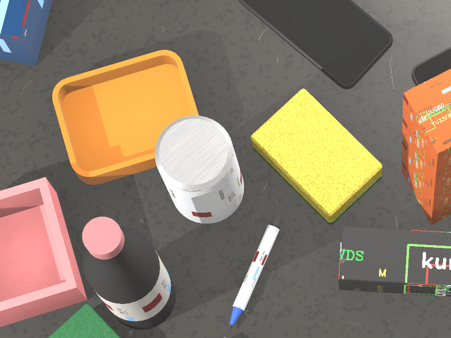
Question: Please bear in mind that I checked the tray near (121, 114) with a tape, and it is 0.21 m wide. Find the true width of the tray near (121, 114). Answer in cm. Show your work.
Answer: Physical span ≈ 21.0 cm (as stated)
So the width is 21.0 cm.
